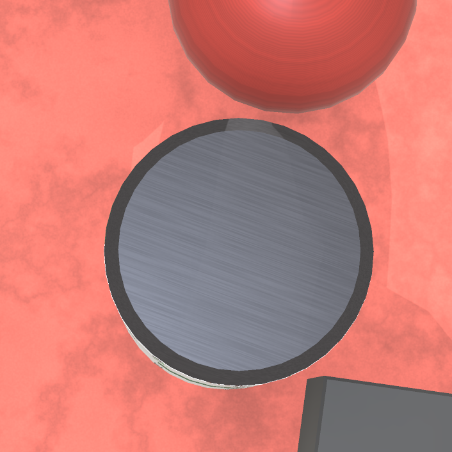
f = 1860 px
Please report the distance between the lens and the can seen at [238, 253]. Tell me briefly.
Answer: Depth: 50.8 centimeters.
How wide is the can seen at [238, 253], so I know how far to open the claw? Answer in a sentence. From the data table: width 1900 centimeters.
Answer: It looks closer to 7.3 centimeters, so I'd double-check that 1900 centimeters.
